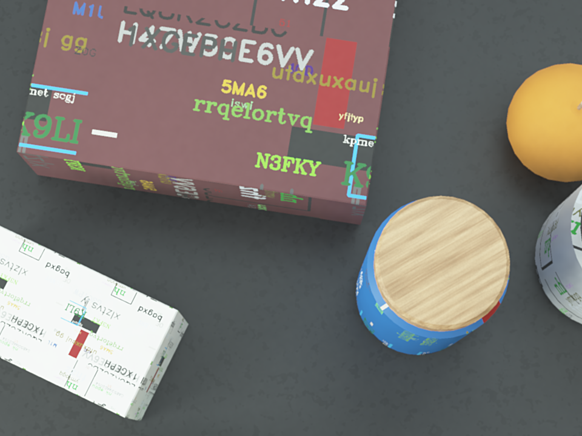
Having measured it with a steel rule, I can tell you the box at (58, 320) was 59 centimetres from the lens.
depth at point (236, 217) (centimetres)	66.5
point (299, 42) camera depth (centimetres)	62.8
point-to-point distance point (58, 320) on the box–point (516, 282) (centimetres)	24.2
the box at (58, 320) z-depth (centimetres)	59
